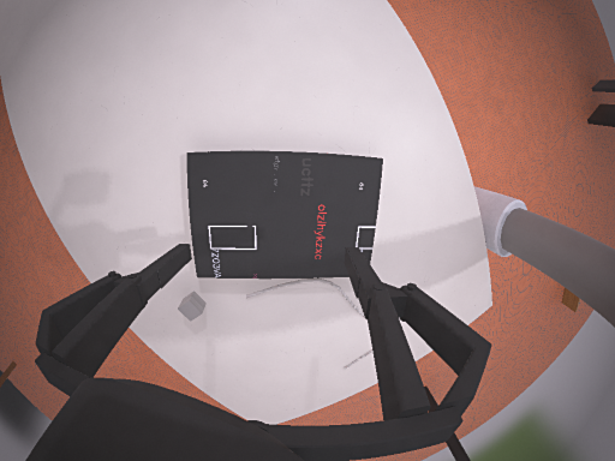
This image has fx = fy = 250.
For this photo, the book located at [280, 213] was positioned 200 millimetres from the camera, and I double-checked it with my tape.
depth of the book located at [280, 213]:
200 millimetres.
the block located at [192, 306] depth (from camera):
214 millimetres.
